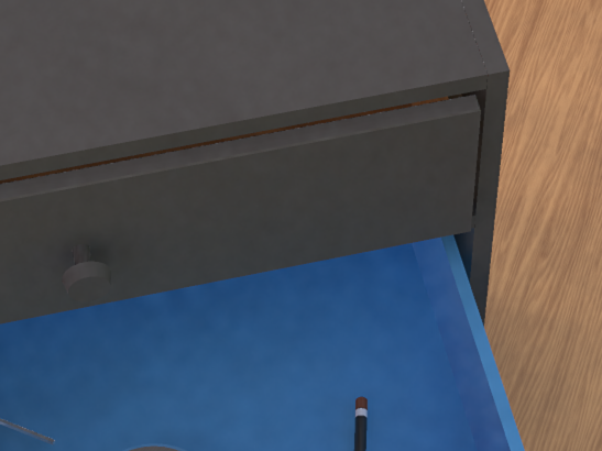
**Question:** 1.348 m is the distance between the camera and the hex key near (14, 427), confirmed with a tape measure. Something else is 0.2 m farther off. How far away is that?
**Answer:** That would be 1.548 m.

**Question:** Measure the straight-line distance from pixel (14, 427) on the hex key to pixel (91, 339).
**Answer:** Straight line: 0.081 m.

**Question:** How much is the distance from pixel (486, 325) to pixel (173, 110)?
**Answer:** 0.622 m

